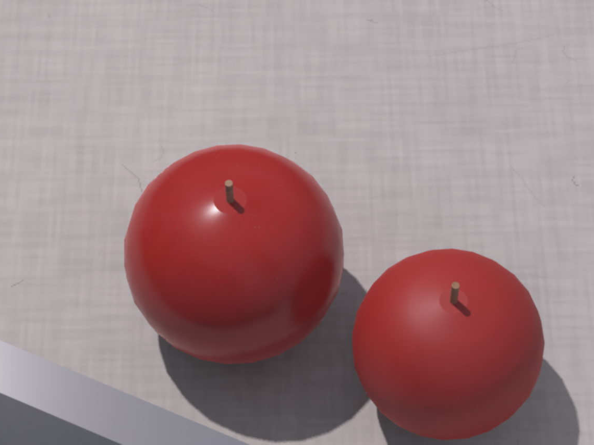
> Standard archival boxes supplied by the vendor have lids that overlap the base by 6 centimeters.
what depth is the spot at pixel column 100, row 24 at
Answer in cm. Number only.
70.8
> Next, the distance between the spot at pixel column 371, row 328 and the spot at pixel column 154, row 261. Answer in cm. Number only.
7.4
